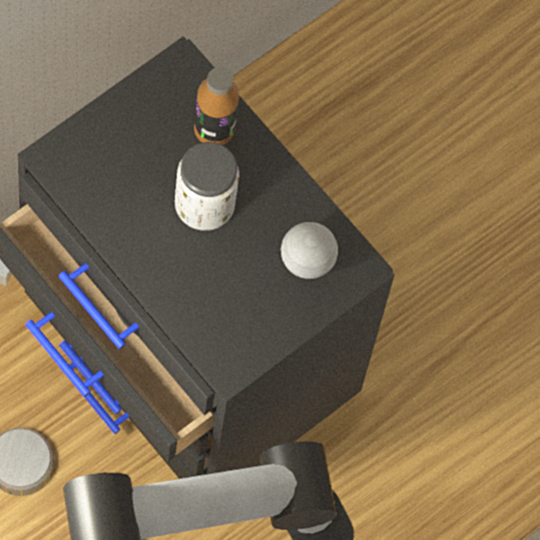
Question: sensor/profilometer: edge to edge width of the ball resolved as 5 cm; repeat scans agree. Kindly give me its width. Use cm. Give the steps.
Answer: Real span: about 5.0 cm (your figure)
Answer: 5.0 cm
